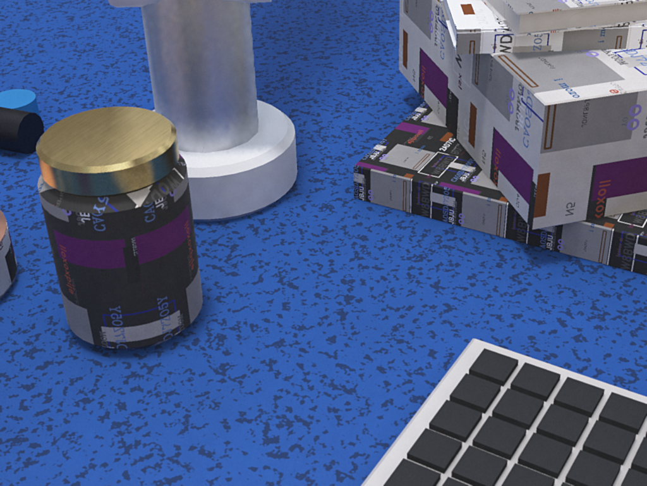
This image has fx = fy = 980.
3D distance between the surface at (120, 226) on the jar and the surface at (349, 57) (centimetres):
37
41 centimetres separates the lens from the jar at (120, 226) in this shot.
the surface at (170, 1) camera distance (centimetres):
49.4
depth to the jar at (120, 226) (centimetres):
41
